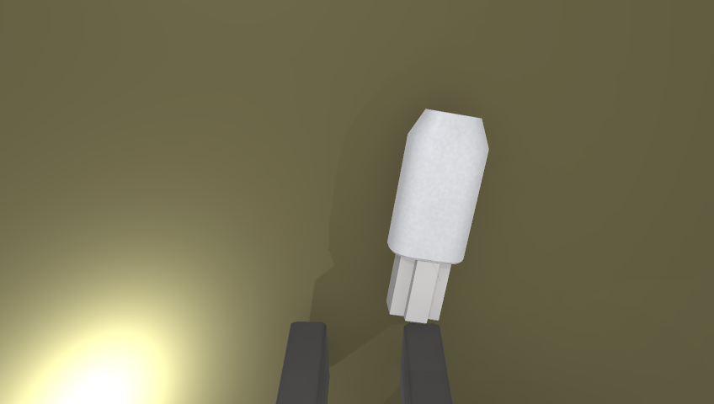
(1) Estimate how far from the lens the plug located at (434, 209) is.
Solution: Around 0.095 m
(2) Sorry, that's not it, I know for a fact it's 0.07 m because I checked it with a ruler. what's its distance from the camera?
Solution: 0.07 m
